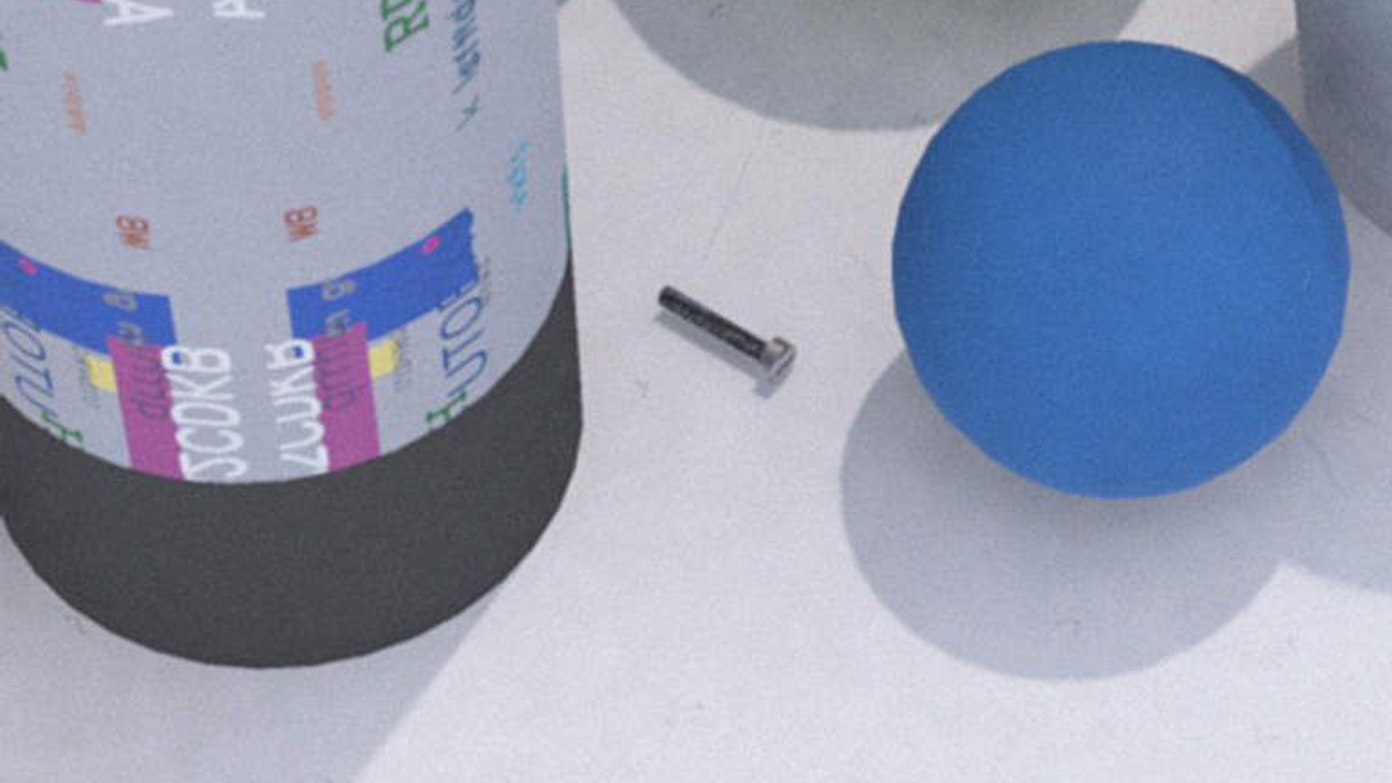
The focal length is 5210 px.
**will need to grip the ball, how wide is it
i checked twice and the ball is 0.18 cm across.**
About 5.6 cm, going by the photo. Is 0.18 cm a typo?

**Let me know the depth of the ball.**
61.5 cm

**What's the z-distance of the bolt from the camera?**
66.7 cm

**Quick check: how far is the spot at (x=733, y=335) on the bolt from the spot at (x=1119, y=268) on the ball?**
7.1 cm

